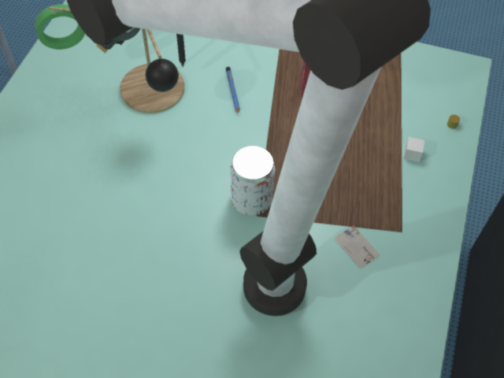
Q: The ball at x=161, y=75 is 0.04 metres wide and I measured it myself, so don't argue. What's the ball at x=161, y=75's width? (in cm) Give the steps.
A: True size = 4.0 cm (from the question)
Answer: 4.0 cm
